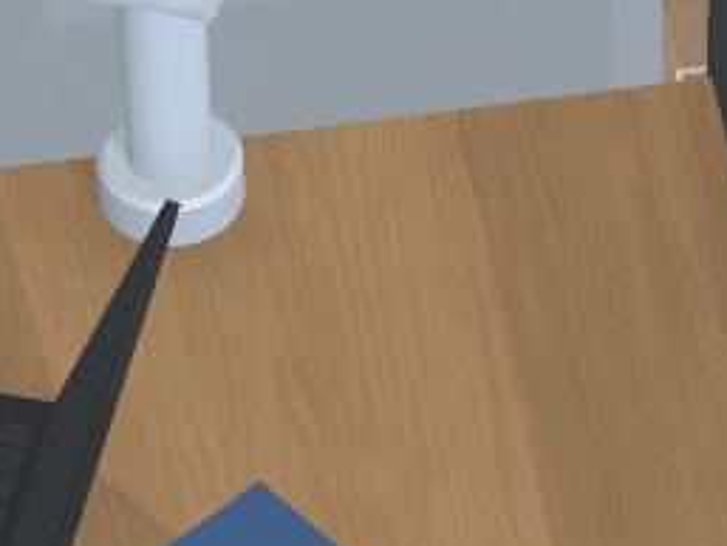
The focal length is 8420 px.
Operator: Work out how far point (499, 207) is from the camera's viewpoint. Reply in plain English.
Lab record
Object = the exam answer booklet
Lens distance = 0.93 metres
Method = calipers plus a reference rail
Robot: In camera coordinates, point (499, 207) has a depth of 4.58 metres.
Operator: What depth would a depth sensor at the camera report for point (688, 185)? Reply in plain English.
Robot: Point (688, 185) has a depth from the camera of 4.58 metres.
